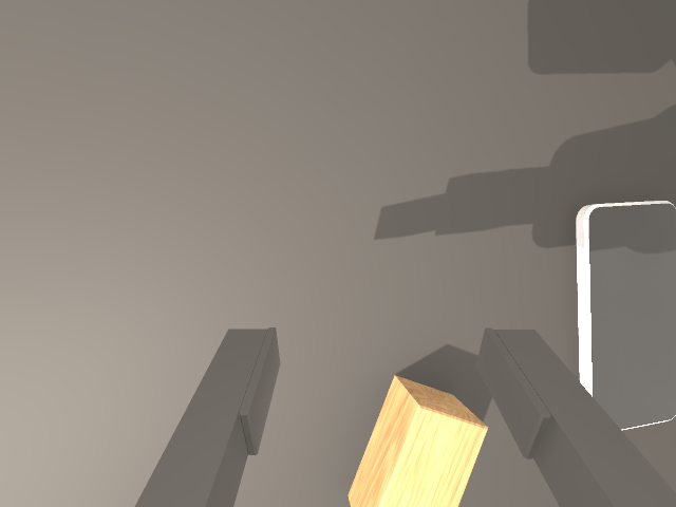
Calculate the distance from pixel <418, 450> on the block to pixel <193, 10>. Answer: 9.6 inches
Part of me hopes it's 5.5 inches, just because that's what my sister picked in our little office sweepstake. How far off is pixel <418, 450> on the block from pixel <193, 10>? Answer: 9.6 inches
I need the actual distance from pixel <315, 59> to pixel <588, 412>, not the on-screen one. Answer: 7.2 inches
